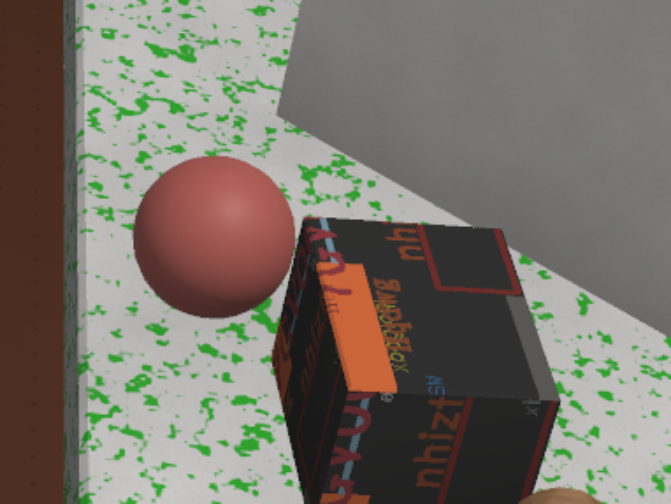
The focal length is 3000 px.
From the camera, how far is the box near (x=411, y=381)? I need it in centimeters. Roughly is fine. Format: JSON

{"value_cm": 71}

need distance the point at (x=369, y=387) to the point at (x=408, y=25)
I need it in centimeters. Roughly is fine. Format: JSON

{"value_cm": 17}

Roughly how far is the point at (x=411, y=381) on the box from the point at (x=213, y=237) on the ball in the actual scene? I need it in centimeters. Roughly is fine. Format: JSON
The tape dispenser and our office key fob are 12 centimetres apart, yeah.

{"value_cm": 8}

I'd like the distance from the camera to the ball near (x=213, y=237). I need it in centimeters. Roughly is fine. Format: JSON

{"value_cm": 77}

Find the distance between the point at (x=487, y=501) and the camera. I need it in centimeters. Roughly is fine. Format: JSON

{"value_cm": 73}

